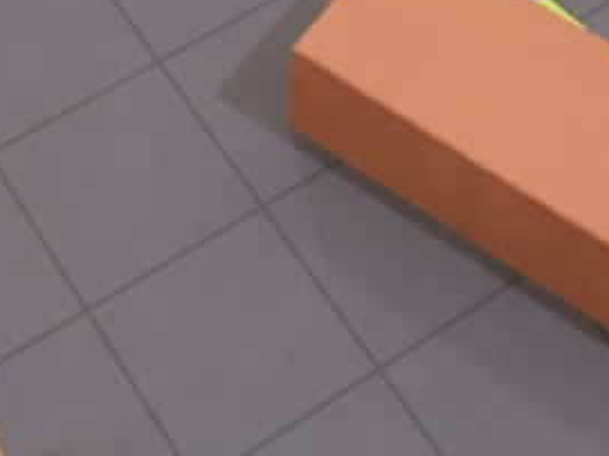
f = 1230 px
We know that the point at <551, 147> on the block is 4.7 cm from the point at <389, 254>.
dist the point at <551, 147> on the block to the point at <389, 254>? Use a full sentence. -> As the crow flies, the point at <551, 147> on the block to the point at <389, 254> is 4.7 cm.
